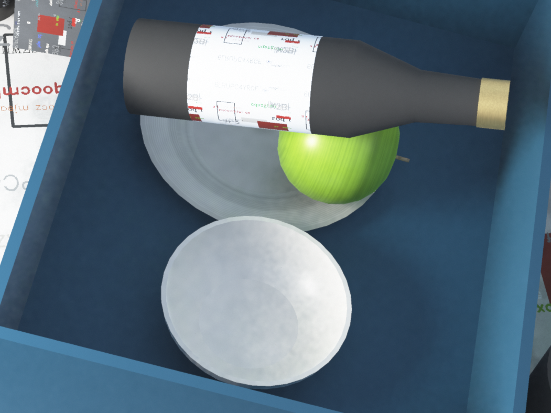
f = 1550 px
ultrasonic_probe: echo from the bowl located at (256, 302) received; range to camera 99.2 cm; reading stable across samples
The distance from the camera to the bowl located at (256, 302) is 99.2 cm.
